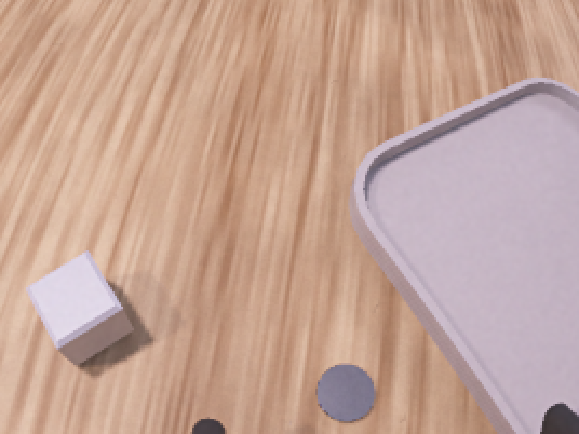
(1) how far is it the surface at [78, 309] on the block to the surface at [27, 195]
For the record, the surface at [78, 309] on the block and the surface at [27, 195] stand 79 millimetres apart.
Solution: 79 millimetres
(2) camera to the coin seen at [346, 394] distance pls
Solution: Depth: 184 millimetres.
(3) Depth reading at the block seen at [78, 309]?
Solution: Depth: 166 millimetres.
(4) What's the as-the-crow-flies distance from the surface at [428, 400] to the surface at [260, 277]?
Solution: 81 millimetres
